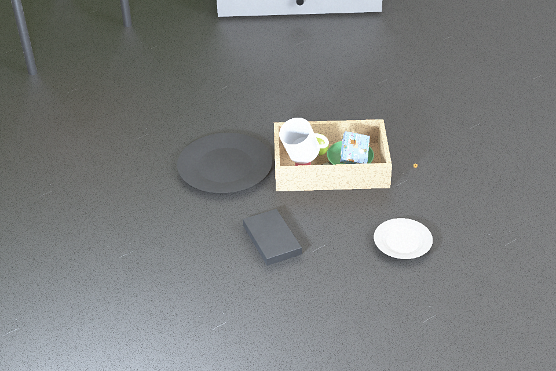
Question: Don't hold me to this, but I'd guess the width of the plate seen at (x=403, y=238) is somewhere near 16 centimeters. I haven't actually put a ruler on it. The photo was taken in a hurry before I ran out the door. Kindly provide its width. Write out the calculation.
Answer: Depth ≈ 222.7 cm
Edge pixels: (374, 238), (432, 238)
Span in the image = 432 - 374 = 58 px
Focal length ≈ 910 px
Real span = depth * span in the image / focal length = 222.7 * 58 / 910 = 14.2 cm
